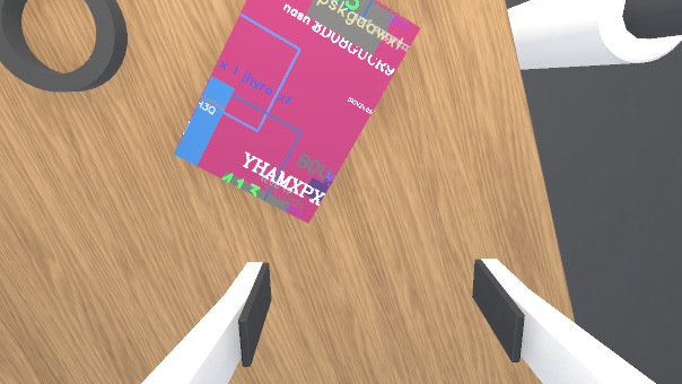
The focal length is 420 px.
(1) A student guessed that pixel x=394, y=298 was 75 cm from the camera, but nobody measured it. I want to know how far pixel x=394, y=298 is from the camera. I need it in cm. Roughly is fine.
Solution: 46 cm.
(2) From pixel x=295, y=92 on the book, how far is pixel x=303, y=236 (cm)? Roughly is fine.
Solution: 15 cm.
